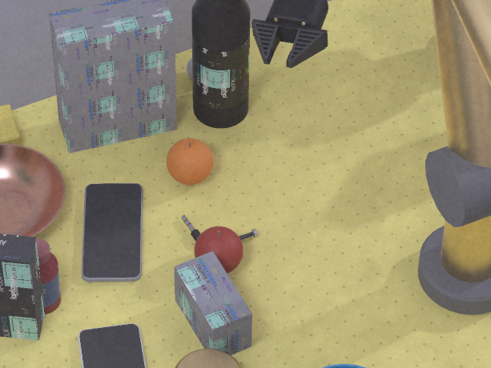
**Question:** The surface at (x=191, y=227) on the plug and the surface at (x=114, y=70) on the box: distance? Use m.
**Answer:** 0.22

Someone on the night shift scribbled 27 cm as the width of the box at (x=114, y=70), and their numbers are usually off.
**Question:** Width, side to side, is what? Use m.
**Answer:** 0.16

